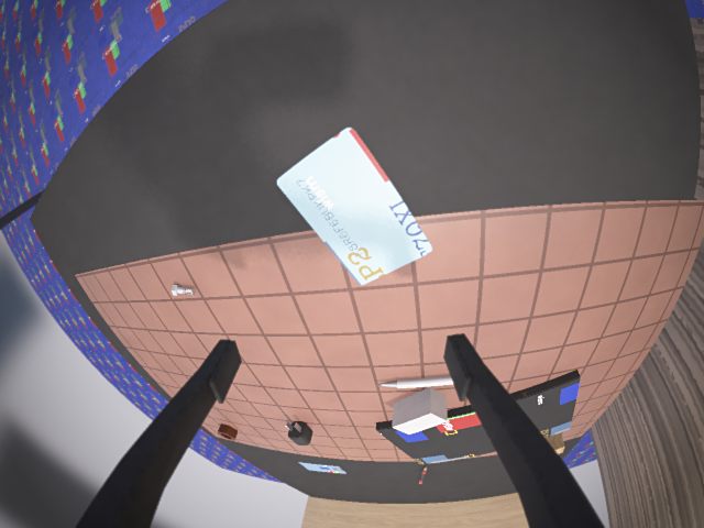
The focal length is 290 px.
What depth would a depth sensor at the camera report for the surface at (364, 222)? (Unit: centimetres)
16.3 cm
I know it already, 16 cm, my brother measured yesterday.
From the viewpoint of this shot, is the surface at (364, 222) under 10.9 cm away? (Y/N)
N
